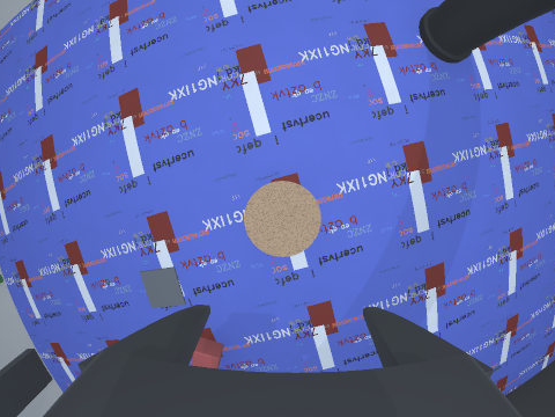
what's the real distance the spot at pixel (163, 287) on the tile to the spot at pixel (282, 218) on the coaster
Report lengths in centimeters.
They're about 19.8 cm apart.

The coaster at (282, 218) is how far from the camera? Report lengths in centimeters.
Estimated at 34.8 cm.

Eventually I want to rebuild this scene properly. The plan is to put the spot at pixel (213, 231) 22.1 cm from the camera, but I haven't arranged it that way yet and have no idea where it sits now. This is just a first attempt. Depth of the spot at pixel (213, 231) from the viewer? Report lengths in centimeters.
About 35.6 cm from the camera.

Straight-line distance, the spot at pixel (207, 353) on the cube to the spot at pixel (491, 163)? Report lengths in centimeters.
Estimated: 50.4 cm.

